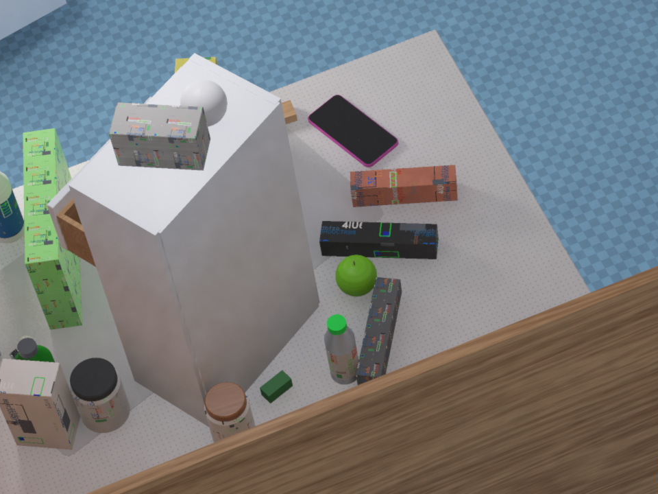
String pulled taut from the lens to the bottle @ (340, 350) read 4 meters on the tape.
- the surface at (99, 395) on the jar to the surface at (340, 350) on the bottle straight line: 0.5 meters
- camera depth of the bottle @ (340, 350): 4 meters
